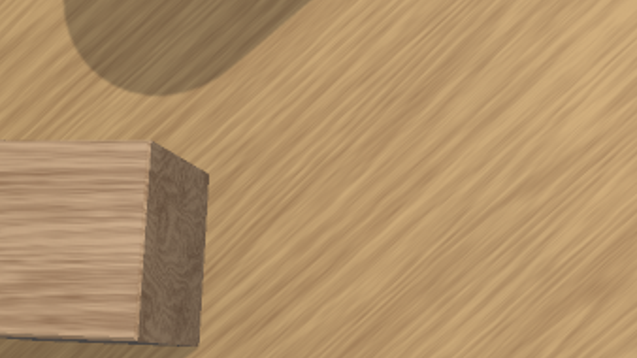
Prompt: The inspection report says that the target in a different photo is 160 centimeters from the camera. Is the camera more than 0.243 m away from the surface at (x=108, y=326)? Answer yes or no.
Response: yes

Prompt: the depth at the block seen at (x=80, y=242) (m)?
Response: about 0.316 m

